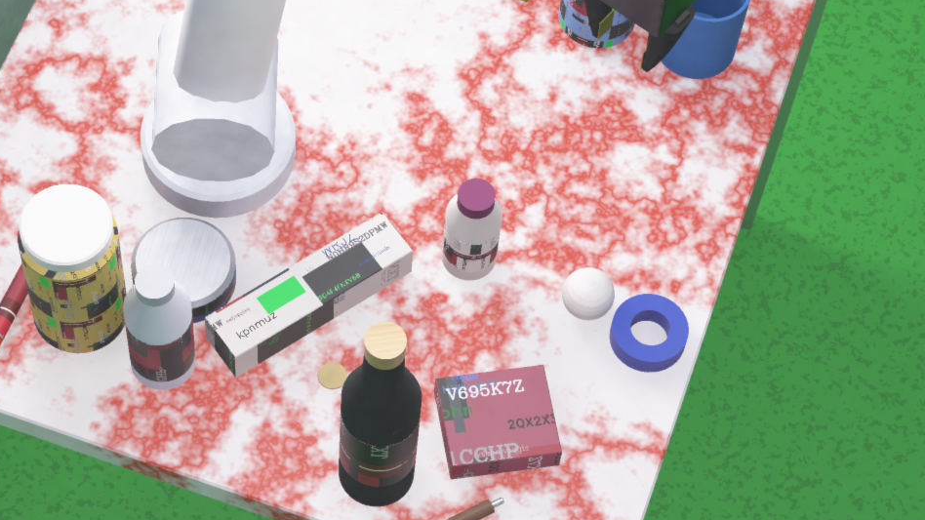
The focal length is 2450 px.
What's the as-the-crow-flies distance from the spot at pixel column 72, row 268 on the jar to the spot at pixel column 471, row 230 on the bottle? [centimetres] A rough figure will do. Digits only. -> 32
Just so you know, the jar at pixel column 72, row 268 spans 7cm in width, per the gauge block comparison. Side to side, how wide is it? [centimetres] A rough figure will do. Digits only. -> 7
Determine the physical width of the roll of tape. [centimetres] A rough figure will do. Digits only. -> 6
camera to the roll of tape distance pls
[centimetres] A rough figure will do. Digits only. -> 186
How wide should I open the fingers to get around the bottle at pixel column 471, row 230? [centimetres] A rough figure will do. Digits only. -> 4
